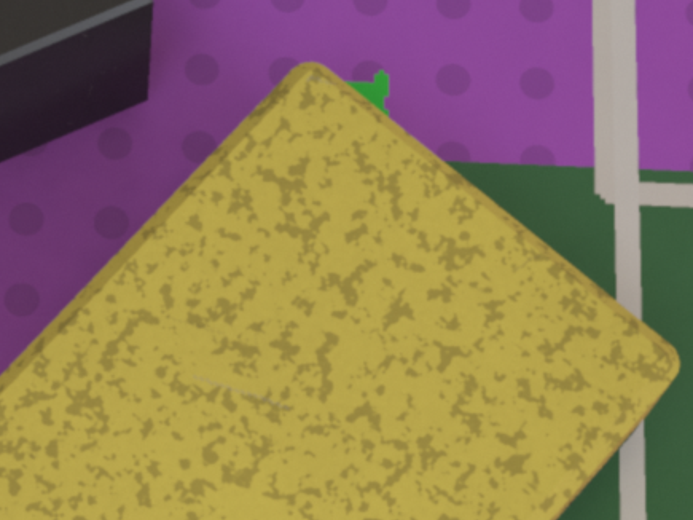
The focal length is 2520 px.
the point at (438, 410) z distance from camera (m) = 0.28
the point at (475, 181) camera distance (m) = 0.32
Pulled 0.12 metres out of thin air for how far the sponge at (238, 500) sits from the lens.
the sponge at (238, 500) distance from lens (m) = 0.28
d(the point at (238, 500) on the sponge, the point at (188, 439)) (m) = 0.01
